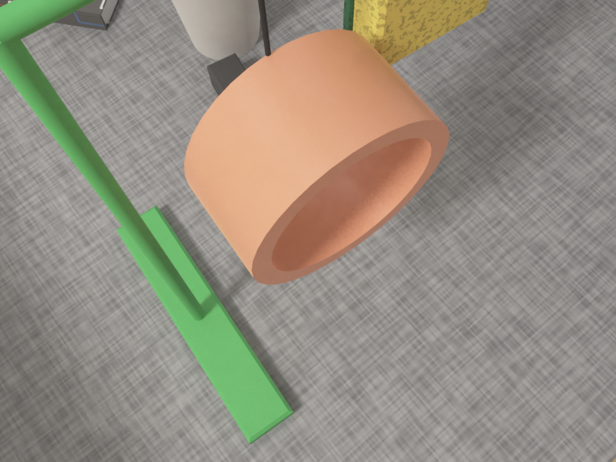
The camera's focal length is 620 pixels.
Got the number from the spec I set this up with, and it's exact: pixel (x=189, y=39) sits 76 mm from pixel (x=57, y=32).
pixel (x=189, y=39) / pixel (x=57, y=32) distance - 76 mm
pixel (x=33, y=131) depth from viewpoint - 331 mm
